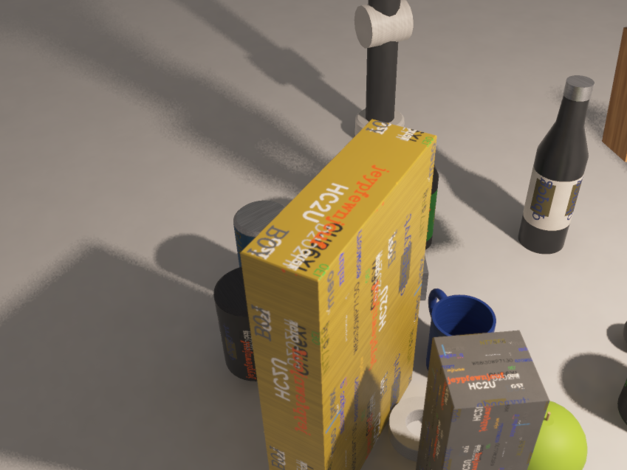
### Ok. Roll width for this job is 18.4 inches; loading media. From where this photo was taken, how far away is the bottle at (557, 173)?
About 31.2 inches.

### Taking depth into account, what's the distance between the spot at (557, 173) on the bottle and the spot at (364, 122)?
About 14.5 inches.

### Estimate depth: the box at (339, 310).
About 17.7 inches.

